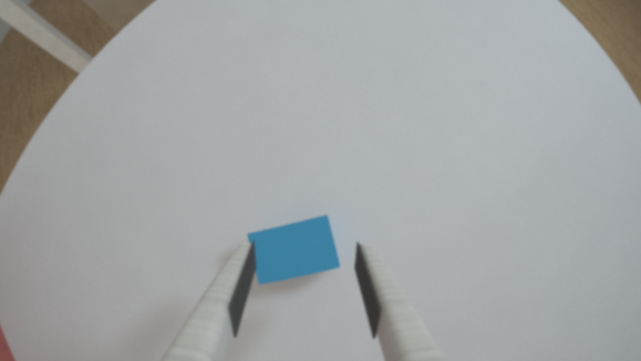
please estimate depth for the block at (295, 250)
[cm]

It's about 14.3 cm away.

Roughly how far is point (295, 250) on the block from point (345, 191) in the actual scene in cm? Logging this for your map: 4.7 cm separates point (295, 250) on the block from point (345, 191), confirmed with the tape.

You said it's 4.7 cm.

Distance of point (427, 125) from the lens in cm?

16.7 cm.

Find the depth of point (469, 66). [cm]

17.3 cm.

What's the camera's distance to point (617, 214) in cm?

The depth is 14.4 cm.

